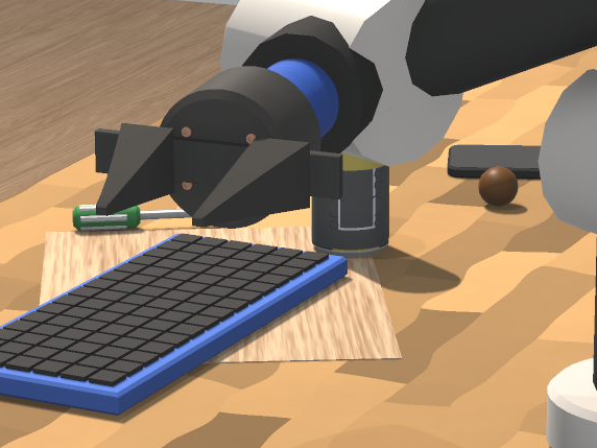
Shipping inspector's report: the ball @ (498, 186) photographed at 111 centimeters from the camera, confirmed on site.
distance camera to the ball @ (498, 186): 111 centimeters
